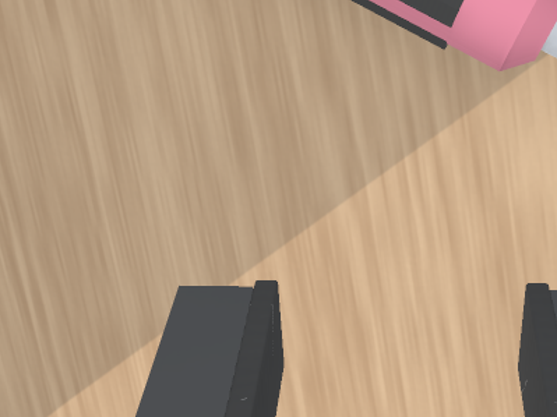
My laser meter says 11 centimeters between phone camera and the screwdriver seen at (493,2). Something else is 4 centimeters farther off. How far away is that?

15 centimeters

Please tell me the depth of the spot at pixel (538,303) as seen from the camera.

~10.1 centimeters

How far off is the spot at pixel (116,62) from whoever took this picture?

~14.7 centimeters

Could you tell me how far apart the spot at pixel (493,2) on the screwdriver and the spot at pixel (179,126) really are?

~5.6 centimeters

